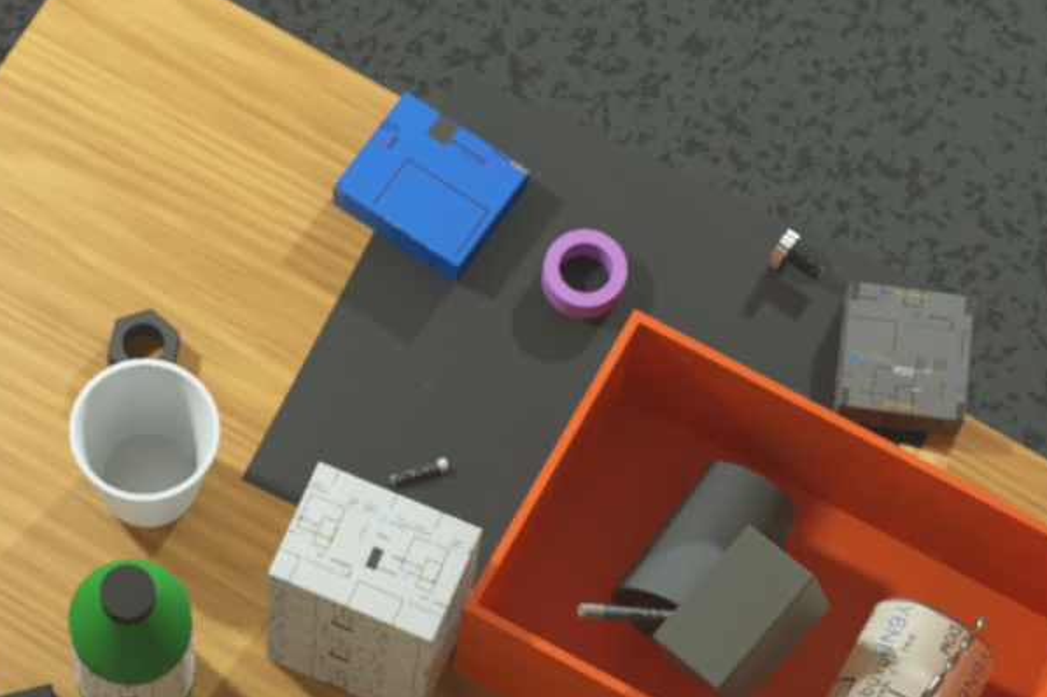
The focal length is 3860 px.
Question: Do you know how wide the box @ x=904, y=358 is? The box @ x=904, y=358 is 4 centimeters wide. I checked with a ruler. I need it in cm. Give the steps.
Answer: Physical span = 4.0 cm (your figure)
So the width is 4.0 cm.
